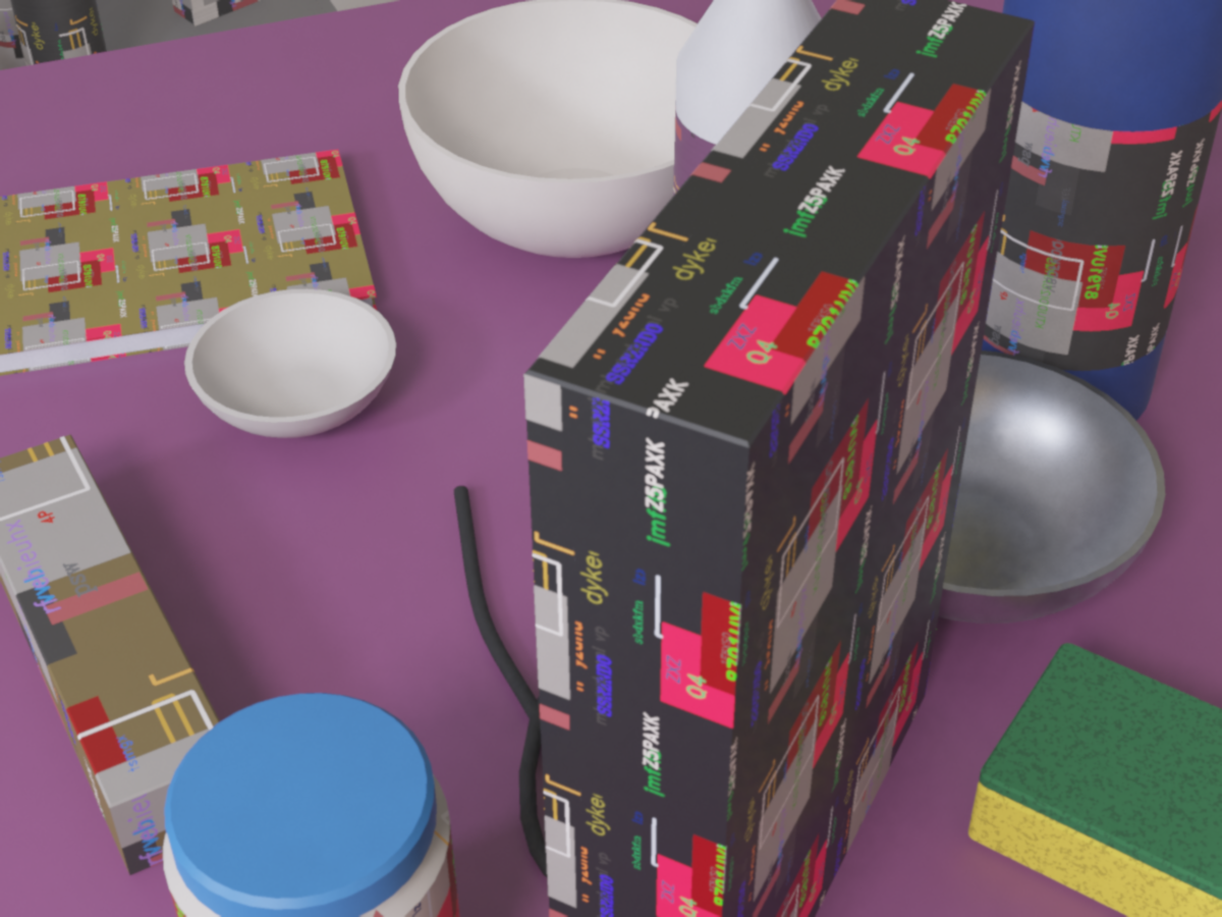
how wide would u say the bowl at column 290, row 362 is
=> The span of the bowl at column 290, row 362 from edge to edge is 8.7 centimeters.
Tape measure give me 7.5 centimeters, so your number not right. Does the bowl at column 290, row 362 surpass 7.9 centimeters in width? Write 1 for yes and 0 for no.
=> 0
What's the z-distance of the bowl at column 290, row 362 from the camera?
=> The distance between the lens and the bowl at column 290, row 362 is 72.7 centimeters.
